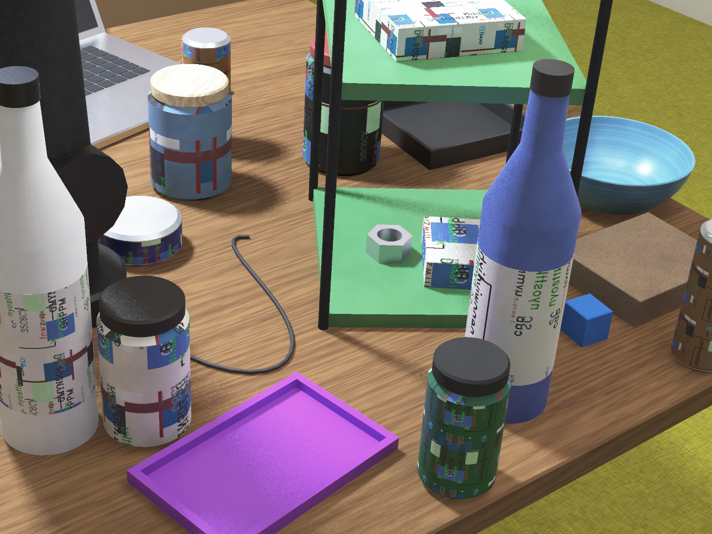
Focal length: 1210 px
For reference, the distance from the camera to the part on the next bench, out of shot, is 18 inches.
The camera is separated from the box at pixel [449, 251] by 45 inches.
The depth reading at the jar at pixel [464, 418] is 34 inches.
